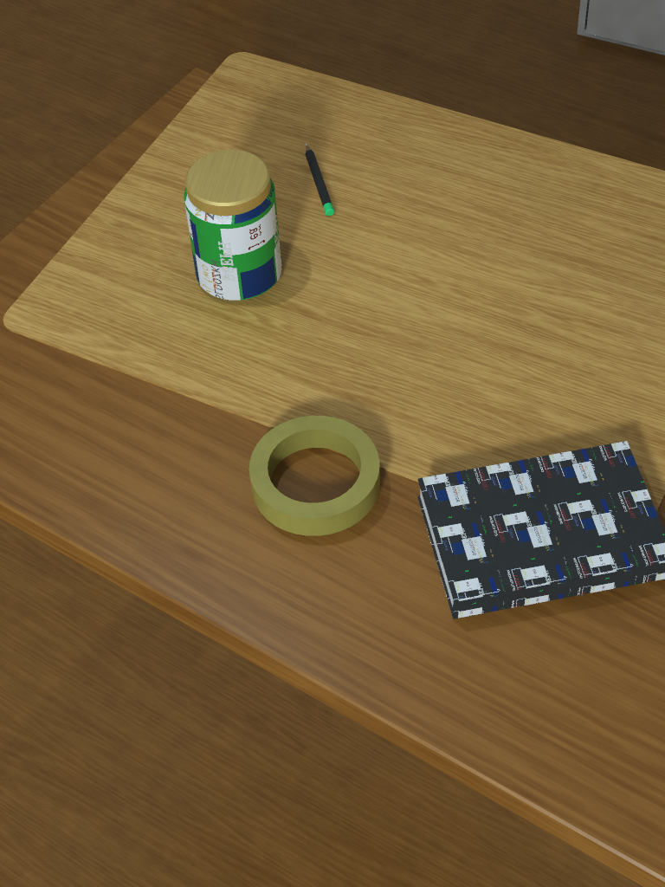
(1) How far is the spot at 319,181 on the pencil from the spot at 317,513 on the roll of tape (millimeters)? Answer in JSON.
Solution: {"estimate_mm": 412}
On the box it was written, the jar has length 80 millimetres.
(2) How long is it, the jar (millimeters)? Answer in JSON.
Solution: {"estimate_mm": 80}
